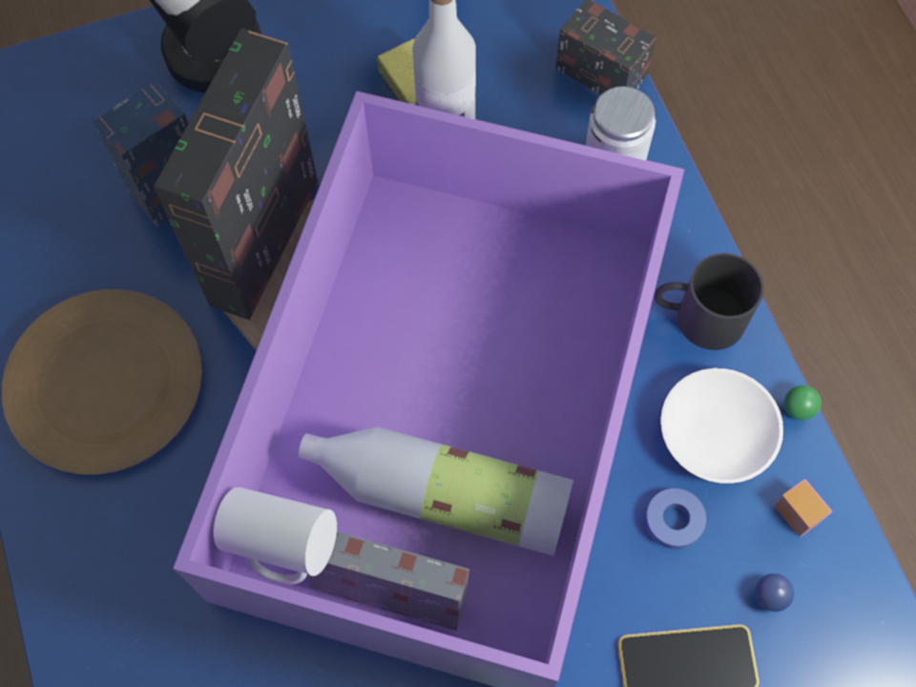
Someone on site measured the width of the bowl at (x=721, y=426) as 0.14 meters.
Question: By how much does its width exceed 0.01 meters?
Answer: Going by the figure you gave, it's 0.13 meters.

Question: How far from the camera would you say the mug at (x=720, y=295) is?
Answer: It's 1.5 meters away.

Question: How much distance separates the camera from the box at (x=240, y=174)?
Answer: It's 1.3 meters away.

